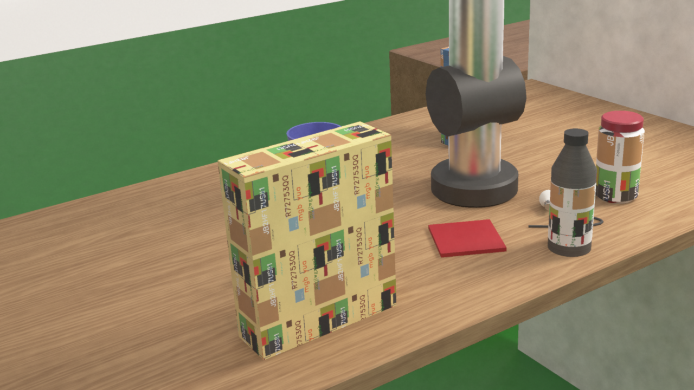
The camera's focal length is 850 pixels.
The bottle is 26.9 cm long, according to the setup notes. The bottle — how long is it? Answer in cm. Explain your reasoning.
Physical size = 26.9 cm (as stated)
Answer: 26.9 cm
